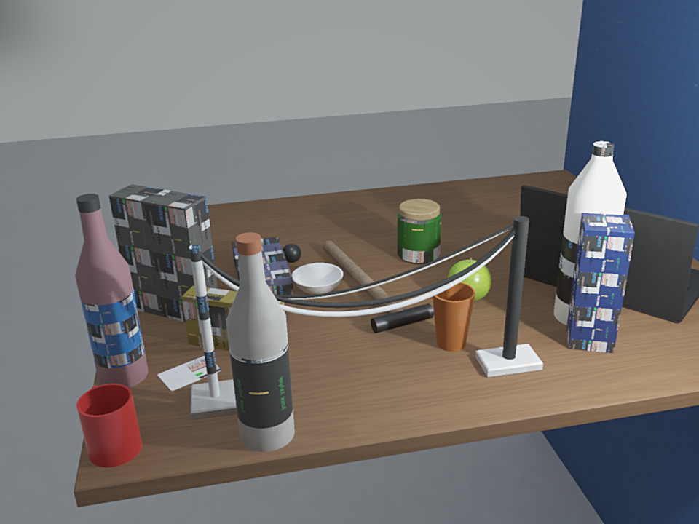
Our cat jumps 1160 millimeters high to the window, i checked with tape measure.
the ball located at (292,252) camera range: 1444 millimeters
